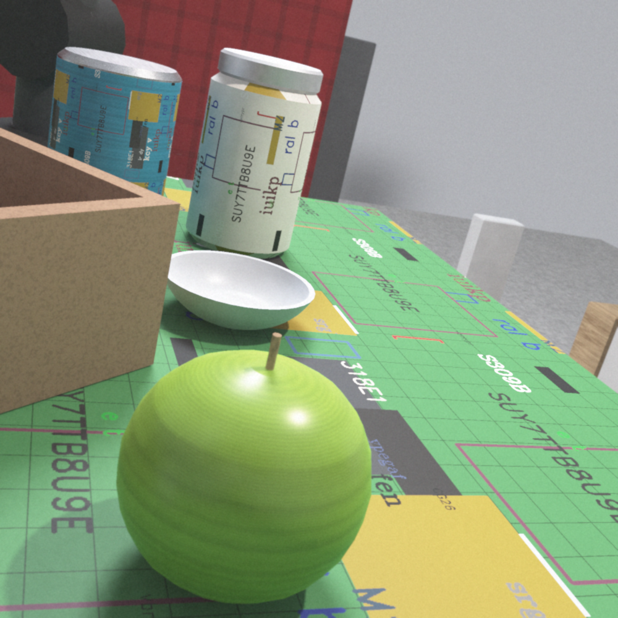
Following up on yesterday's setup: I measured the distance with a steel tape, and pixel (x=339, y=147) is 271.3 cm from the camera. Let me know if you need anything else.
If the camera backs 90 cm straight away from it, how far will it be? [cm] 361.3 cm.
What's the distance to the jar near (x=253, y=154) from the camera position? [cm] 48.8 cm.
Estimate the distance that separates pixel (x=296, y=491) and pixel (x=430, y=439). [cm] 15.9 cm.
